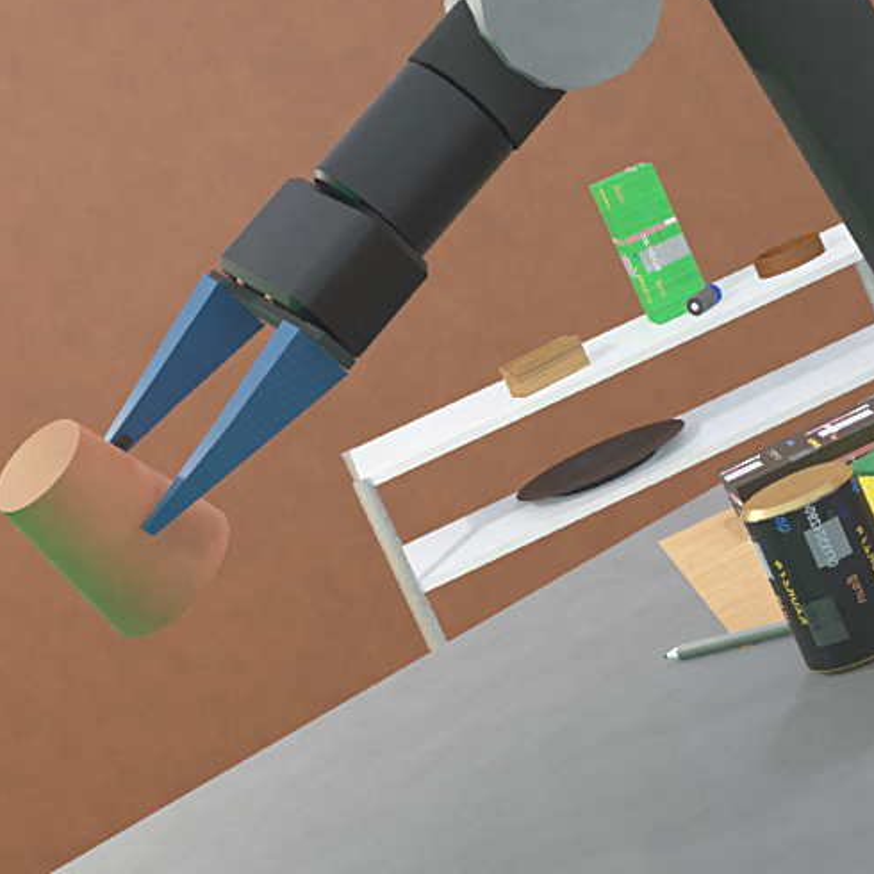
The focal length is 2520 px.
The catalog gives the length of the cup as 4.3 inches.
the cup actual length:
4.3 inches.
